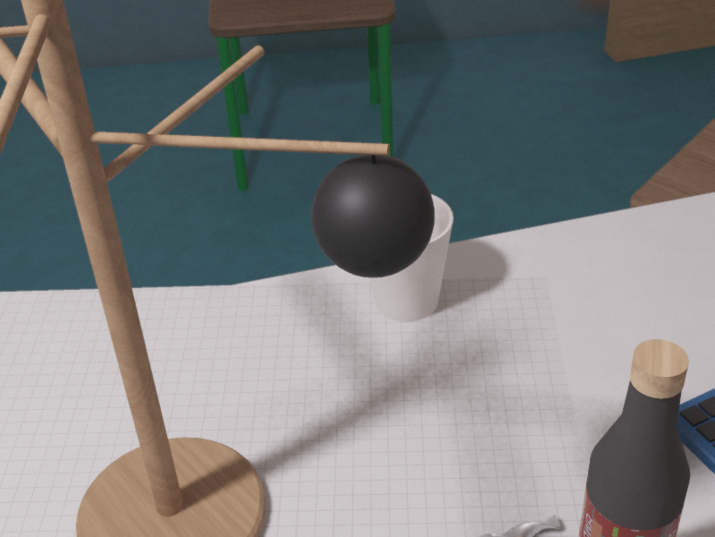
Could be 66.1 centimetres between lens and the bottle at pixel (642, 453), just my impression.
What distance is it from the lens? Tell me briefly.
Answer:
Looks like 60.1 centimetres.
